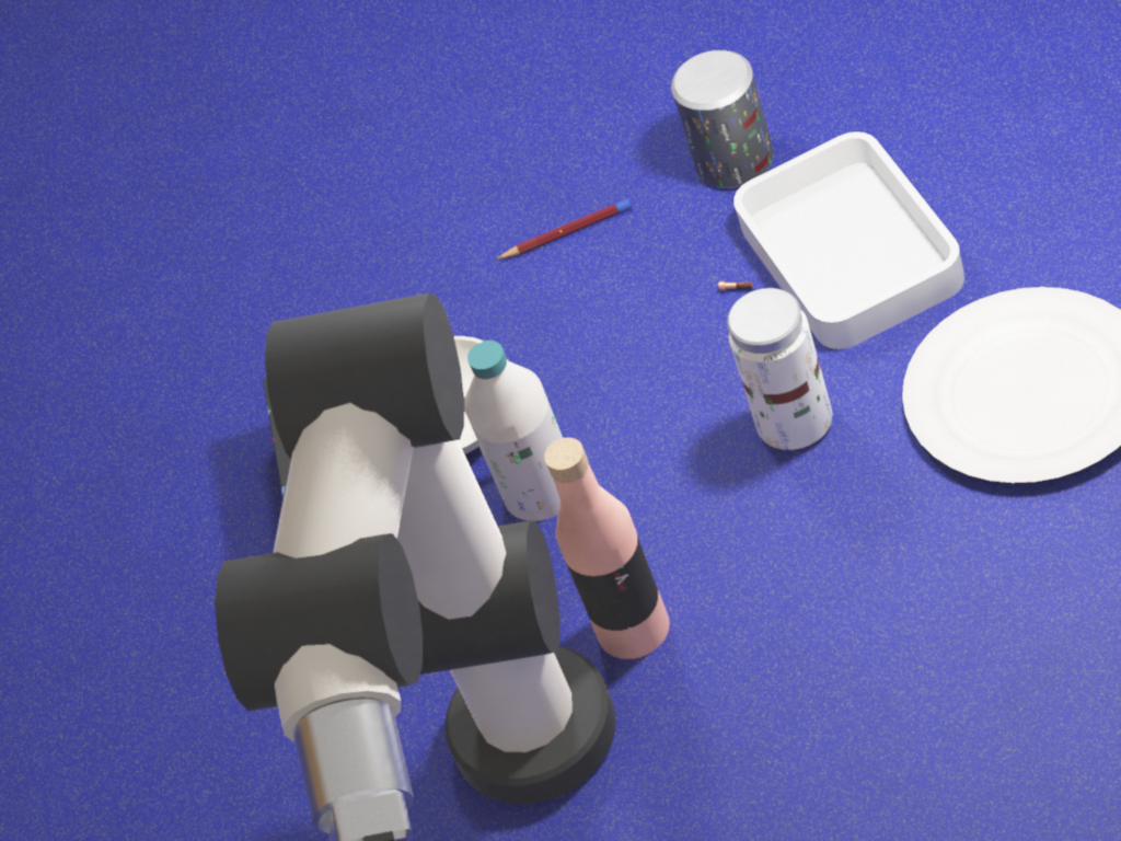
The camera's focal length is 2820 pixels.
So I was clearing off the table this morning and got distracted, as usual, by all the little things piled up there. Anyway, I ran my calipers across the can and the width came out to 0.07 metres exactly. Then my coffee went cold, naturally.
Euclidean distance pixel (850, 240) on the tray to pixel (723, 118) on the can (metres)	0.15
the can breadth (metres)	0.07
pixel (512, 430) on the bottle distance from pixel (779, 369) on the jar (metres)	0.22
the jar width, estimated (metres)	0.06
